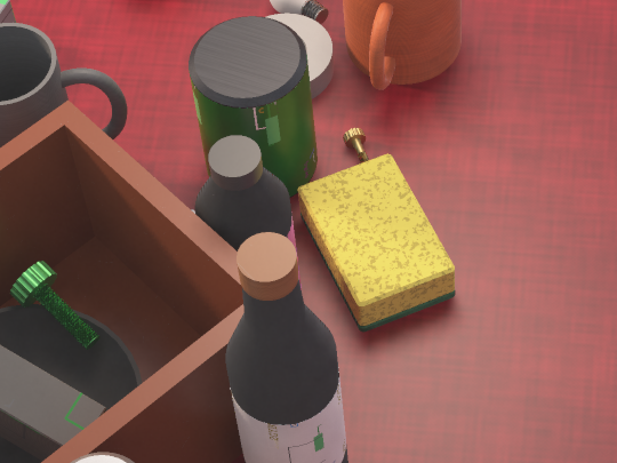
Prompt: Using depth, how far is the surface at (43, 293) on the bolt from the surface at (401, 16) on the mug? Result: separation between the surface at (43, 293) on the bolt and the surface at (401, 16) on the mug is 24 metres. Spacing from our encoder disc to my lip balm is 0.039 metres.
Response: That 24 metres doesn't fit this picture. I'd estimate 0.296 metres.

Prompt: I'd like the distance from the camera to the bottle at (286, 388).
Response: Around 1.012 metres.

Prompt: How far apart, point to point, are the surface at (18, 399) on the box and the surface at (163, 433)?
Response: About 0.086 metres apart.

